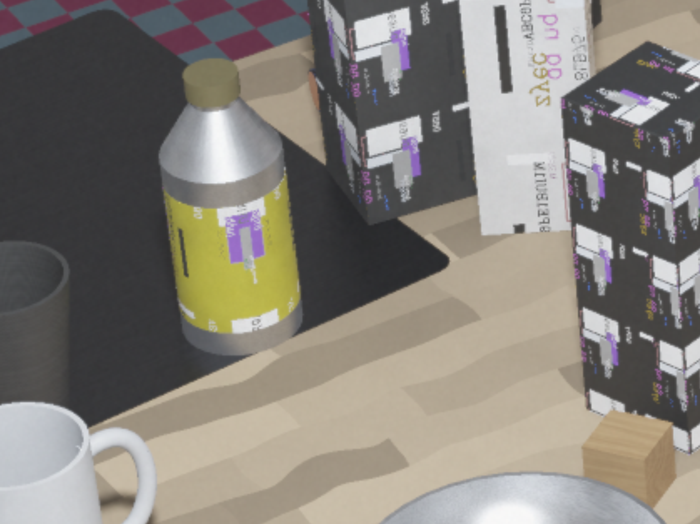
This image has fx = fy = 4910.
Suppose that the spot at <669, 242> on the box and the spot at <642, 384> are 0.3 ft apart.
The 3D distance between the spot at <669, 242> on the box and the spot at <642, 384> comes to 0.3 ft.
